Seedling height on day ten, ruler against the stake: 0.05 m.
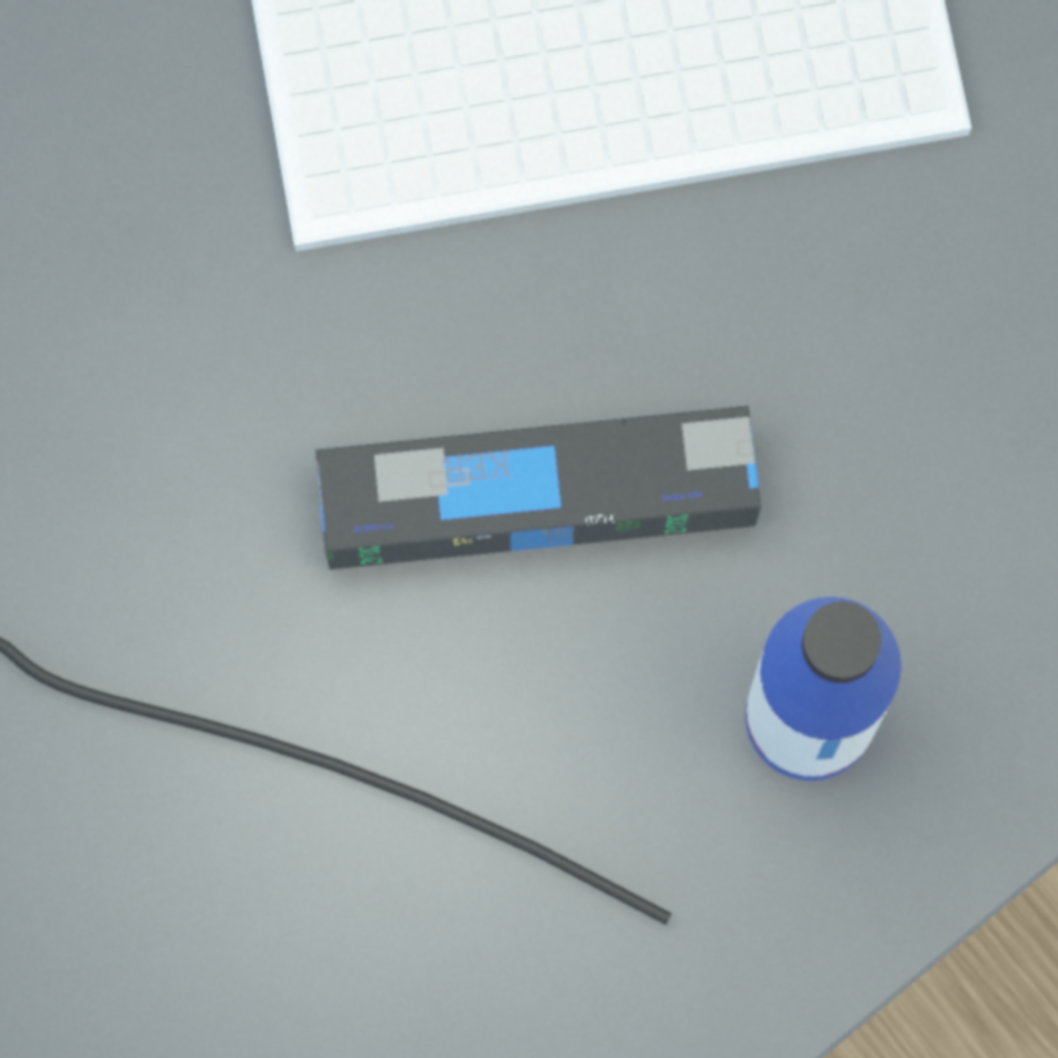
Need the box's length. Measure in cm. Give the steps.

Depth ≈ 163.7 cm
Edges: (322, 509), (754, 465)
Apparent span = √((754 − 322)² + (509 − 465)²) = 434 px
Focal length ≈ 3870 px
Actual span = depth × apparent span / focal length = 163.7 × 434 / 3870 = 18.4 cm
